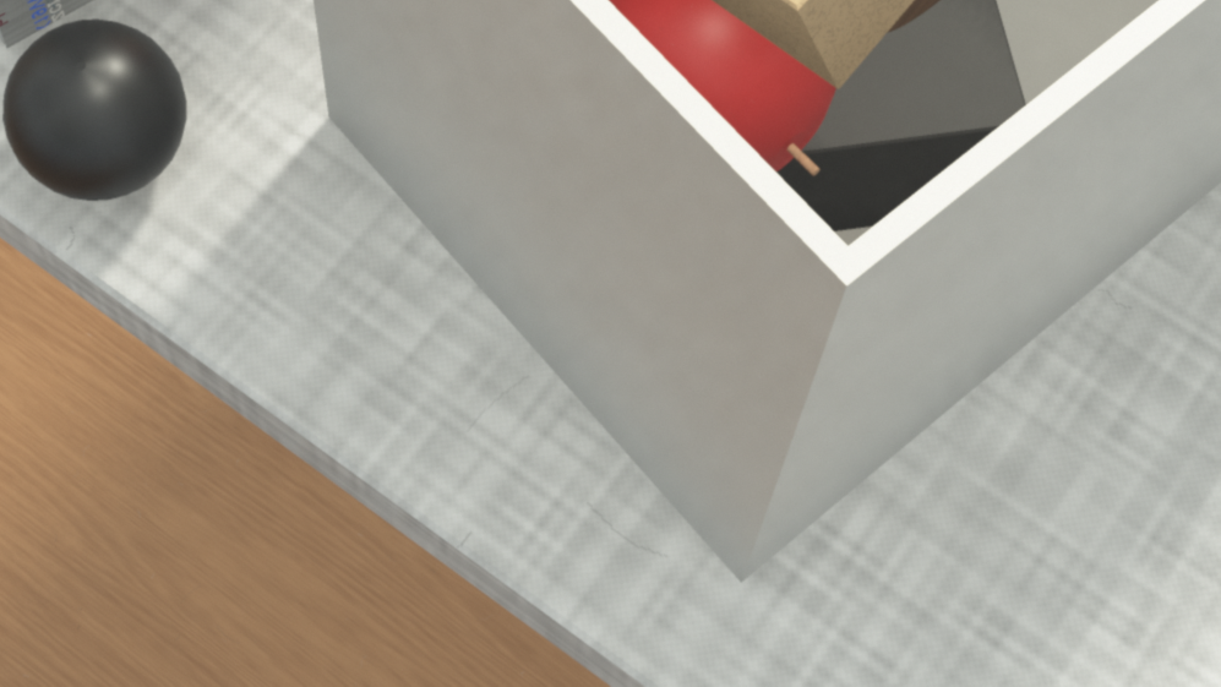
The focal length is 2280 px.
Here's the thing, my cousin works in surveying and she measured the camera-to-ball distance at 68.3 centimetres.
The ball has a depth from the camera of 68.3 centimetres.
